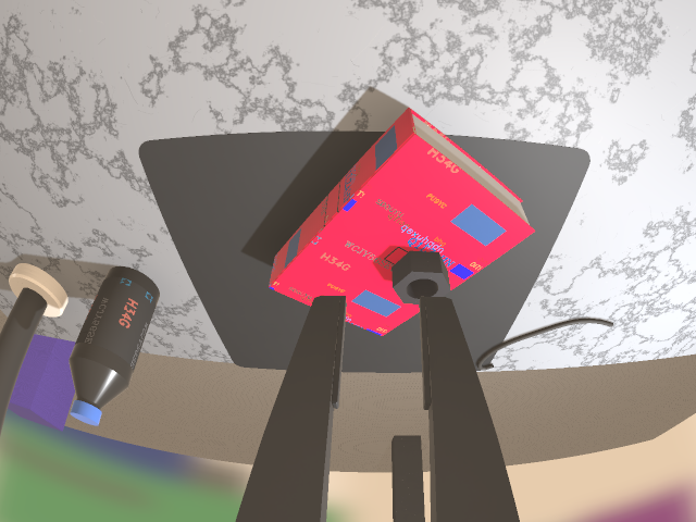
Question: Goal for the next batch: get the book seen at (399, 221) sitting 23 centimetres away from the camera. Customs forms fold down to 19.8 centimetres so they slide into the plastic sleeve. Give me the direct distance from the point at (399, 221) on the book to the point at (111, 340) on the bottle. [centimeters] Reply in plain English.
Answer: Straight line: 28.2 centimetres.

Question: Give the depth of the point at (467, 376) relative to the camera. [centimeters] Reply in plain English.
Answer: Somewhere near 8.6 centimetres.

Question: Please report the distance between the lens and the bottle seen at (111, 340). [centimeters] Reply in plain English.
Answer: Roughly 31.6 centimetres.

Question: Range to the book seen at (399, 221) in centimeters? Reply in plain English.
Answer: About 26.3 centimetres.

